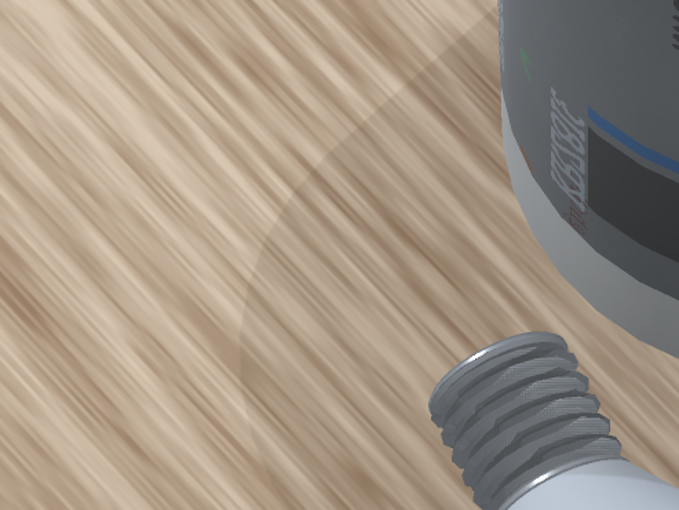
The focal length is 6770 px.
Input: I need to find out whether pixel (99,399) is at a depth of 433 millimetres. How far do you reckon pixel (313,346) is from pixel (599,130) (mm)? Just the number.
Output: 55
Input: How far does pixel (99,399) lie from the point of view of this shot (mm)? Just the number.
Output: 742
